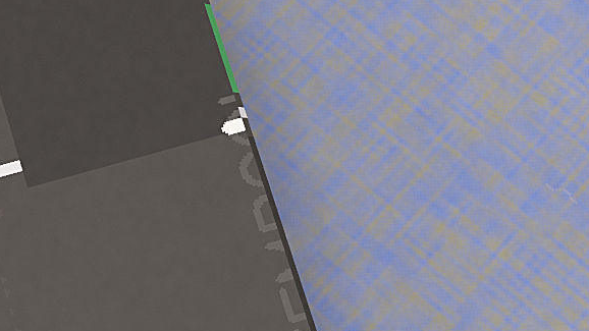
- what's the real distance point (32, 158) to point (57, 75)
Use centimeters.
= 1.1
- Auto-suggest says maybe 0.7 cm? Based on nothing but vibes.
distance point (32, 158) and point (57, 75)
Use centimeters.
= 1.1
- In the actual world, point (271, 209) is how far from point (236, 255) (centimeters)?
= 0.7
